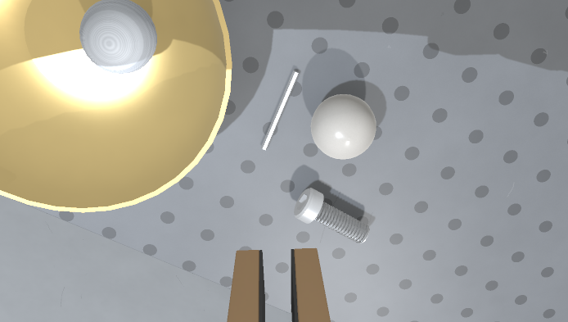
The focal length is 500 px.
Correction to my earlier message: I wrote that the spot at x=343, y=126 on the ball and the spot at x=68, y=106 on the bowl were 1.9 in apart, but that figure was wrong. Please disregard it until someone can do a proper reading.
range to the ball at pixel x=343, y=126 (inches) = 12.1
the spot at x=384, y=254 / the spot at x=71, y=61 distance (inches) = 10.6
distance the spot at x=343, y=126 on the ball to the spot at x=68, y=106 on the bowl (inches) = 7.2
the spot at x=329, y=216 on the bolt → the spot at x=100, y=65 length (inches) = 7.2
